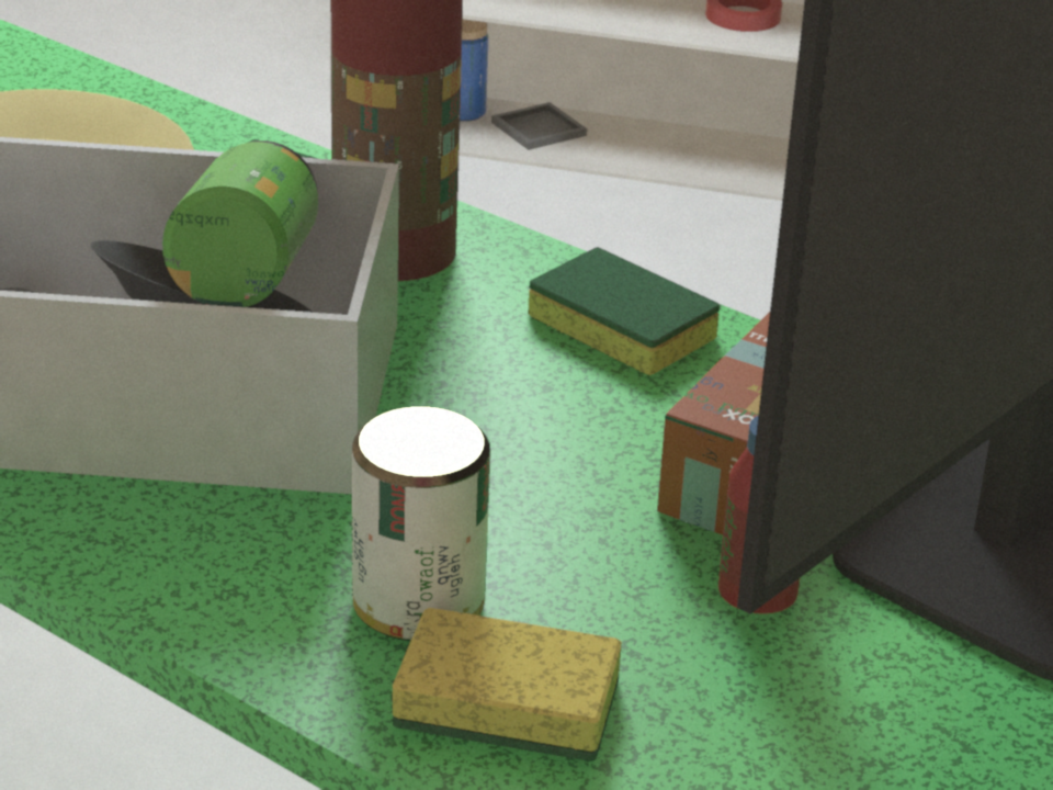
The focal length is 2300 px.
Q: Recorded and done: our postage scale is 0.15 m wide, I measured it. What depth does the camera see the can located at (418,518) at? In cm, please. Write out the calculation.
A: Real size: about 7.2 cm
Edge pixels: (352, 524), (487, 524)
Apparent size = 487 - 352 = 135 px
Distance = focal length * real size / apparent size = 2300 * 7.2 / 135 = 122.7 cm
